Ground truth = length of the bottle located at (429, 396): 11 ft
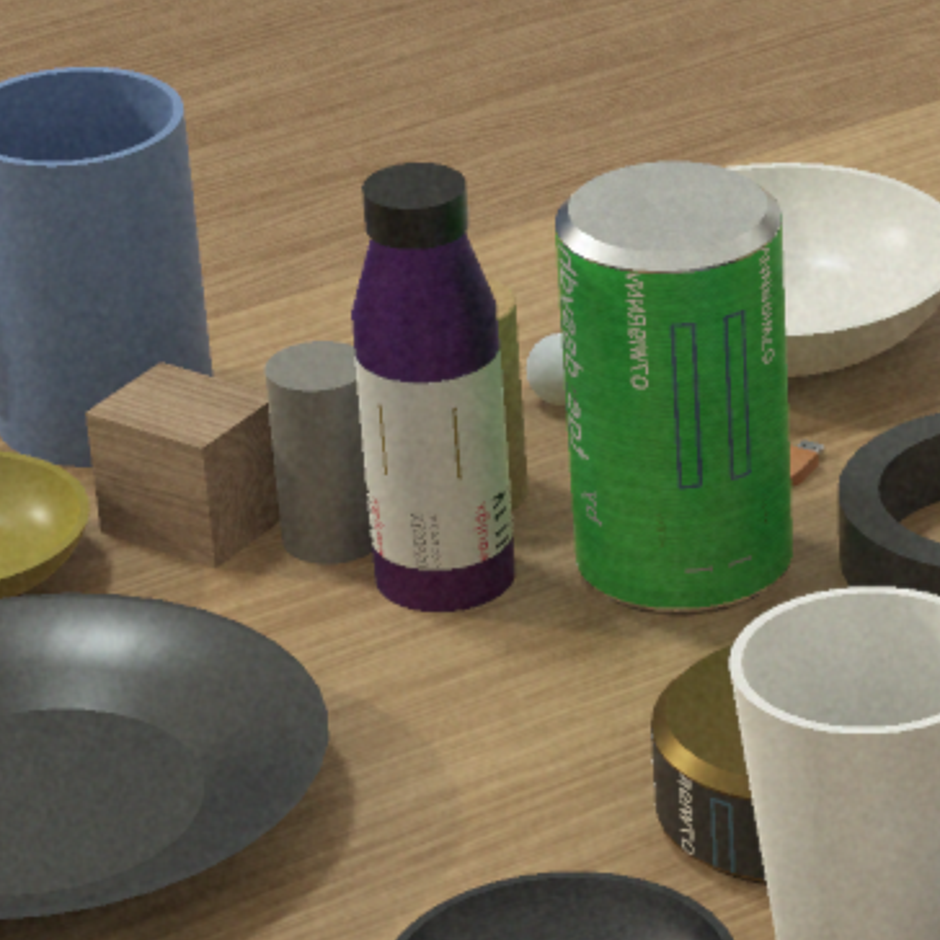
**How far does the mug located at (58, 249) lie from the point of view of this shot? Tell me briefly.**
I'd say 4.9 ft.

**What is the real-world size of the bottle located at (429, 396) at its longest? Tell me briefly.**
About 0.4 ft, going by the photo. Is 11 ft a typo?

